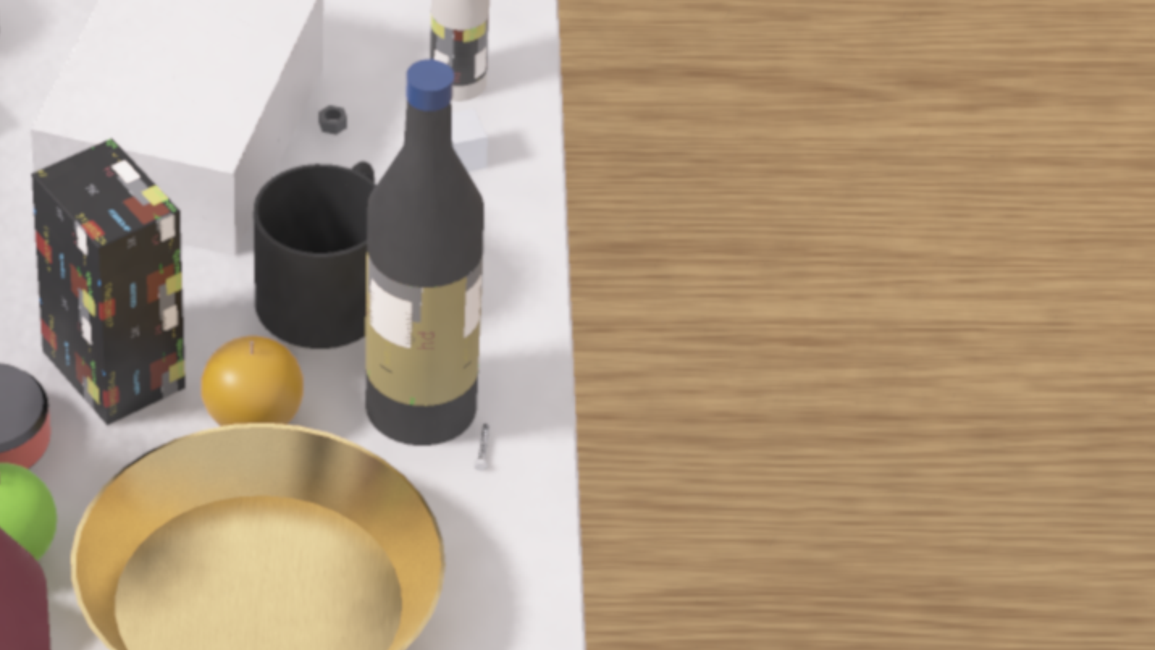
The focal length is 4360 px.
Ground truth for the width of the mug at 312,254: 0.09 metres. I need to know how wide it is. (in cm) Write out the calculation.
Real size ≈ 9.0 cm (as stated)
No estimate is needed, so the answer is 9.0 cm.
